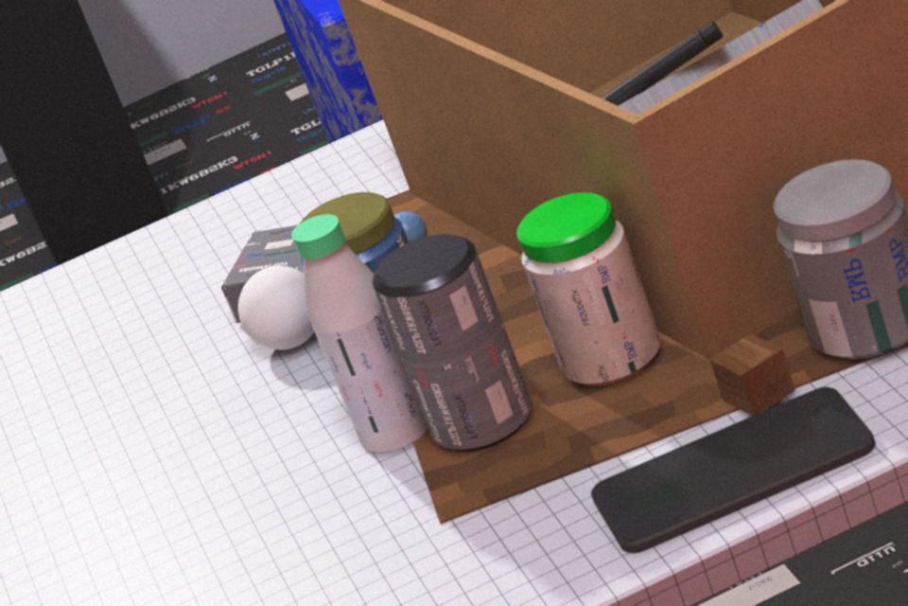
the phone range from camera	1.62 m.
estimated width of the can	0.06 m.
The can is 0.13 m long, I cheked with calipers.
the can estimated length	0.13 m.
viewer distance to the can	1.64 m.
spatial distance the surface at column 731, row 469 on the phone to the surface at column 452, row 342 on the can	0.18 m.
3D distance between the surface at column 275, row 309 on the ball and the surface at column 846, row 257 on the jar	0.42 m.
